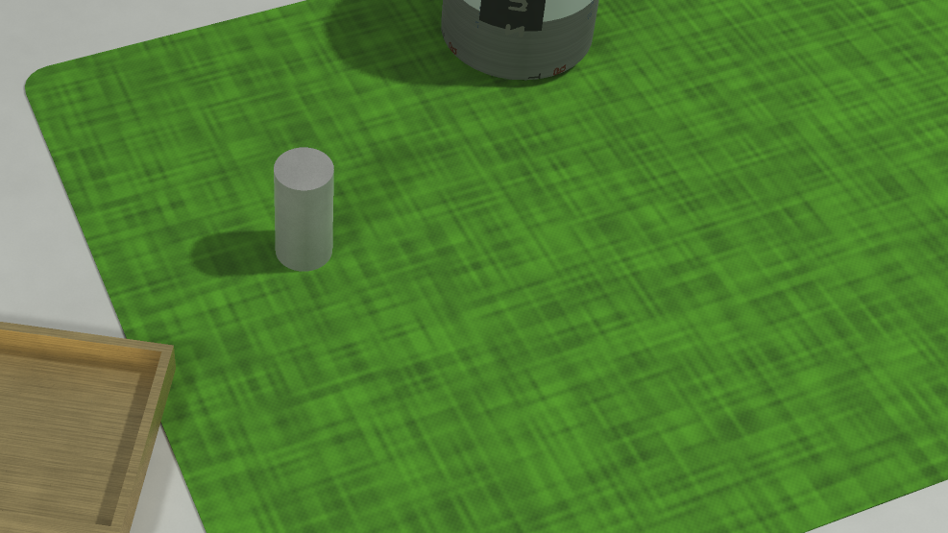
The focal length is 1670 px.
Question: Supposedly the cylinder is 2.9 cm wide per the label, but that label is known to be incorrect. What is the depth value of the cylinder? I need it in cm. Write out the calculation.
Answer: Actual size ≈ 2.8 cm
Endpoints: (275, 209), (332, 209)
Size in pixels = 332 - 275 = 57 px
Depth = focal length * actual size / size in pixels = 1670 * 2.8 / 57 = 82.0 cm
